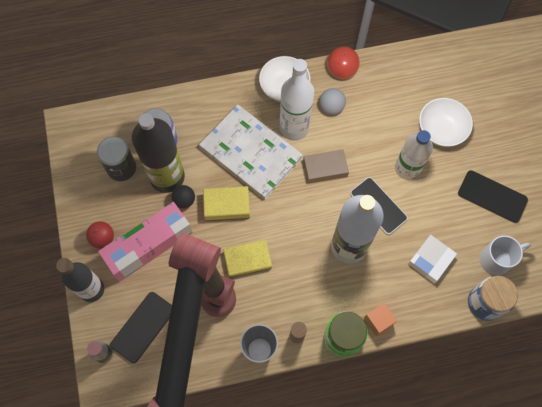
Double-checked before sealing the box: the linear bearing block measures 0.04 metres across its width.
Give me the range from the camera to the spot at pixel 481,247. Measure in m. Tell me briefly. Measured from the camera, the spot at pixel 481,247 is 1.63 metres away.
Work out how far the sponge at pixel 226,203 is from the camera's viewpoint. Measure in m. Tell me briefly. The distance from the camera to the sponge at pixel 226,203 is 1.63 metres.
